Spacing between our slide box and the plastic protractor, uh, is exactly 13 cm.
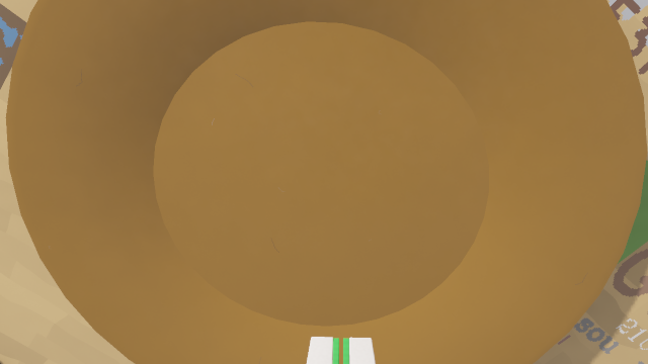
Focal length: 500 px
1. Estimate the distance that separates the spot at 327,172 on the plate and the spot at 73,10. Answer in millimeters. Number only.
93
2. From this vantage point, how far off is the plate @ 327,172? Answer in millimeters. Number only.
175
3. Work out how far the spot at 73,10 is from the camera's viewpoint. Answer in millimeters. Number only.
147
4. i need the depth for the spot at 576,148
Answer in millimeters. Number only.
158
